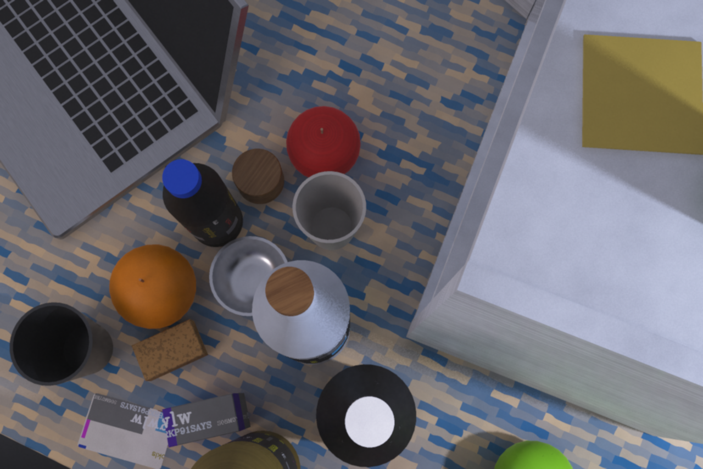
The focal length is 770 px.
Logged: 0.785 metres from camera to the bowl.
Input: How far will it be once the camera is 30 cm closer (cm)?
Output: It works out to 48.5 cm.
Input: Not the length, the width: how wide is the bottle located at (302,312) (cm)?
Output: 7.4 cm wide.
